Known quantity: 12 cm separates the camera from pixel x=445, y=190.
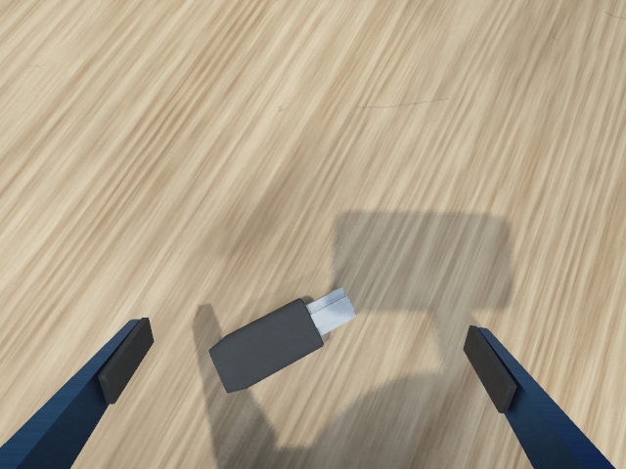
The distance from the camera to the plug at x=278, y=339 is 9 cm.
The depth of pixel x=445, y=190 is 12 cm.
